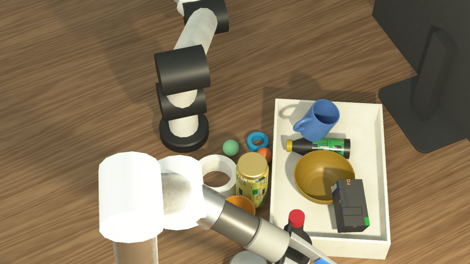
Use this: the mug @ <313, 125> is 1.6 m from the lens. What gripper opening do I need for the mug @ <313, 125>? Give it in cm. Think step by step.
Distance from the camera = 160.0 cm (as stated)
Edges: (307, 111), (329, 131)
Apparent span = sqrt((329 - 307)**2 + (131 - 111)**2) = 30 px
Focal length ~ 740 px
Real span = distance from the camera * apparent span / focal length = 160.0 * 30 / 740 = 6.5 cm
